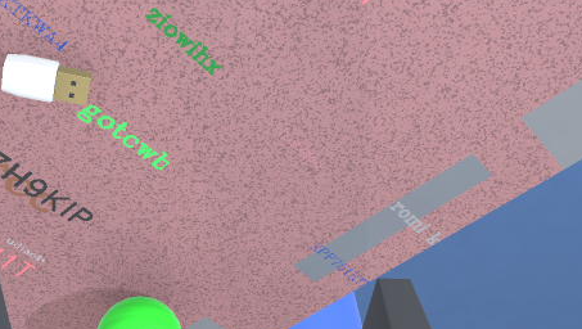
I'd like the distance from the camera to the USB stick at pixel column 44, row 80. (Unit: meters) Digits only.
0.222
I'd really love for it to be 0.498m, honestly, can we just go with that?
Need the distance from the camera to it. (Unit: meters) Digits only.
0.222
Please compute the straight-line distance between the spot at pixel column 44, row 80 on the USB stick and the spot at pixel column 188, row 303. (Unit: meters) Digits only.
0.142
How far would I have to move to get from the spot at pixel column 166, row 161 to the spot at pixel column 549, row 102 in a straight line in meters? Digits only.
0.148
